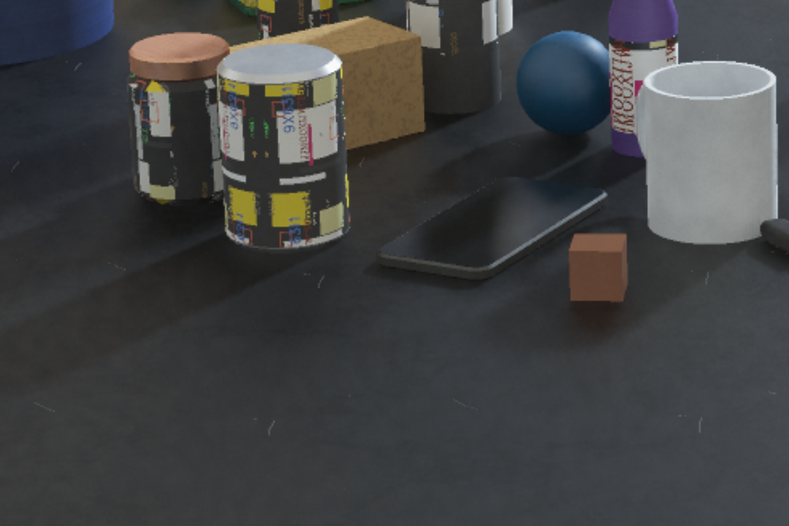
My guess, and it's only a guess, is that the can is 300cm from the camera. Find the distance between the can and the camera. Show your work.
Physical size ≈ 12.5 cm
Opposite edges: (277, 43), (288, 251)
Size in the image = √((288 - 277)² + (251 - 43)²) = 208 px
Focal length ≈ 3660 px
Distance from the camera = focal length × physical size / size in the image = 3660 × 12.5 / 208 = 220.0 cm
